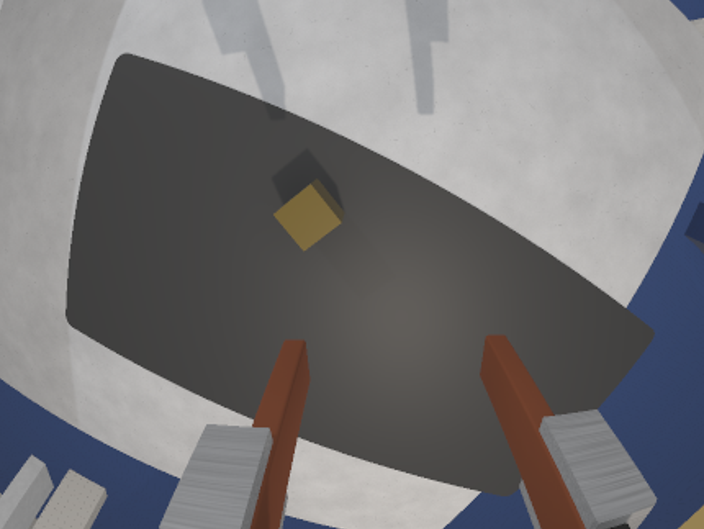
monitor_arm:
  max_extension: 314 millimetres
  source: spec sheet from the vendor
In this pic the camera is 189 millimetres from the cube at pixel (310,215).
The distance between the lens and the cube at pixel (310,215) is 189 millimetres.
